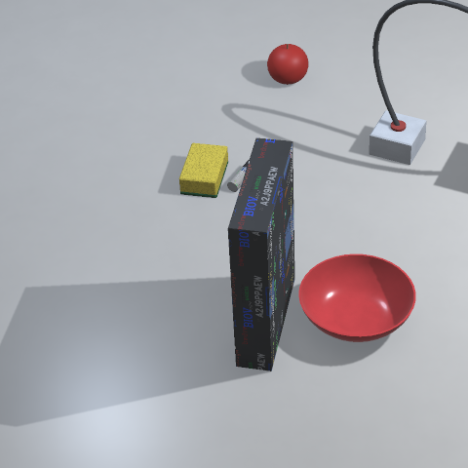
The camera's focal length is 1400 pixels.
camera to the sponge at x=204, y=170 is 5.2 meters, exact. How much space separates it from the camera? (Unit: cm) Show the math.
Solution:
Depth = 520.0 cm, as given
Answer: 520.0 cm
